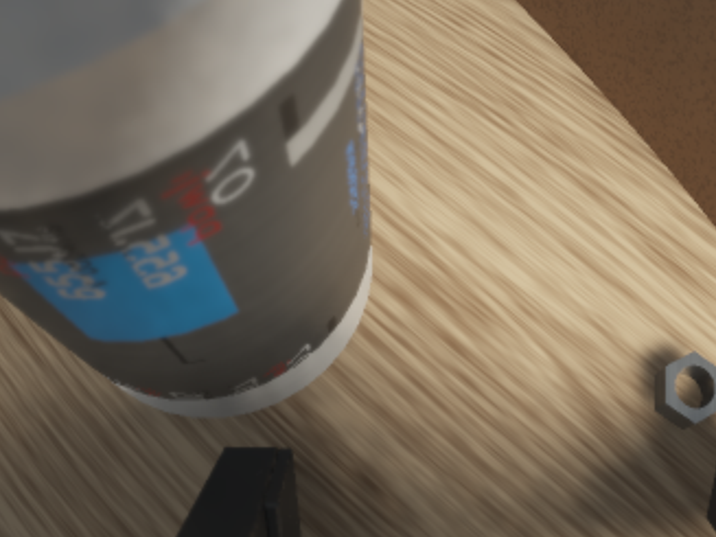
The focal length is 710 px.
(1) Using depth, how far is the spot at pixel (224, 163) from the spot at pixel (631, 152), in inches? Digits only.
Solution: 4.7
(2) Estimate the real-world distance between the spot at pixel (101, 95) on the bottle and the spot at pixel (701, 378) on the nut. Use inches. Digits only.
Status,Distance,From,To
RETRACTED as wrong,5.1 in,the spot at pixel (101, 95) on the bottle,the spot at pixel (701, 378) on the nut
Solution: 4.9
